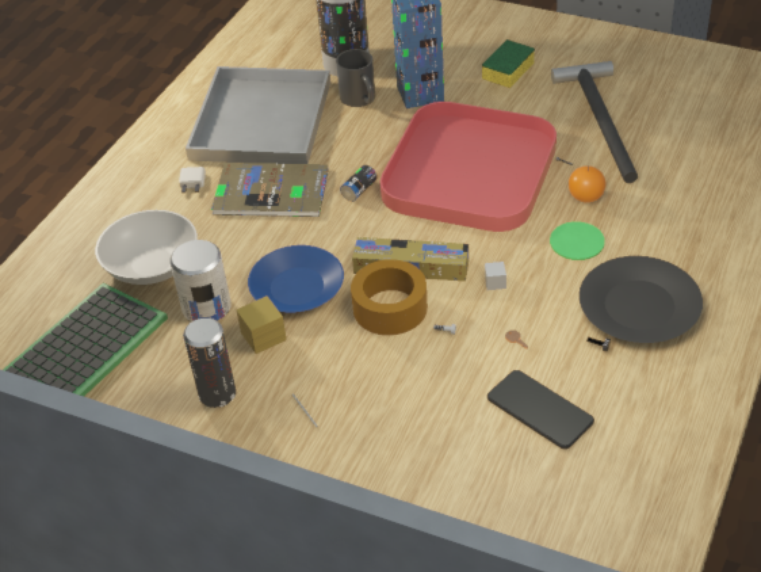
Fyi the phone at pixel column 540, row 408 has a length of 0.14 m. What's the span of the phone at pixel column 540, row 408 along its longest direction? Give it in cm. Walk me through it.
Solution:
Actual span = 14.0 cm (as stated)
There's nothing to calculate: the length is 14.0 cm.
